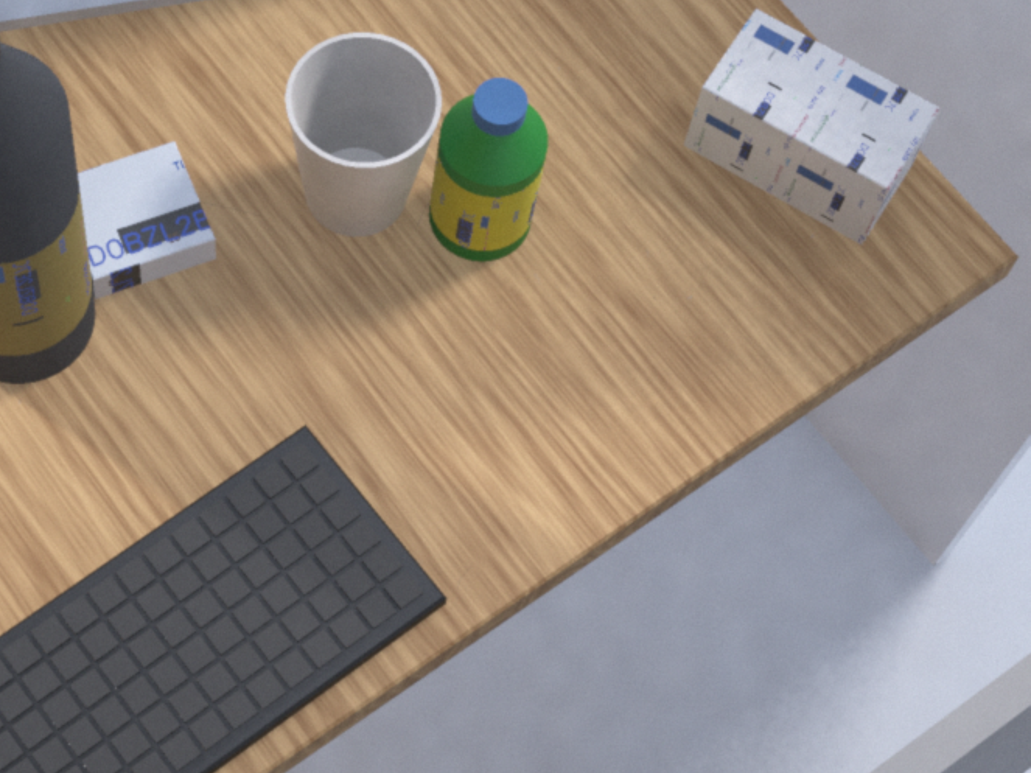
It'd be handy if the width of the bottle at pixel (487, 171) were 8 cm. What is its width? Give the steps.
Distance from the camera ~ 139.2 cm
Edge pixels: (436, 159), (539, 179)
Size in the image = sqrt((539 - 436)**2 + (179 - 159)**2) = 105 px
Focal length ~ 2460 px
True size = distance from the camera * size in the image / focal length = 139.2 * 105 / 2460 = 5.9 cm
